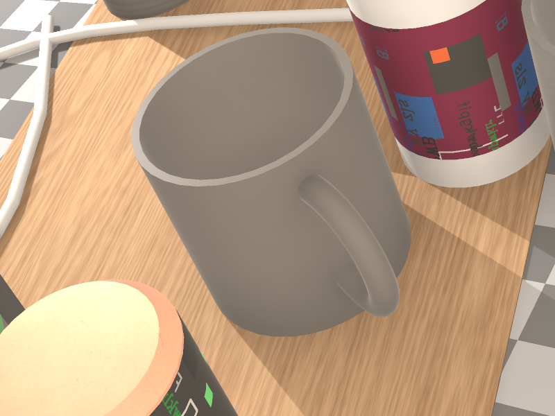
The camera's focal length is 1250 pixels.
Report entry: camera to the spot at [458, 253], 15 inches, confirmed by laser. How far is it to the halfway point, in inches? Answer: 7.5 inches
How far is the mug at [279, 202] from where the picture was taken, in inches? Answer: 13.4 inches
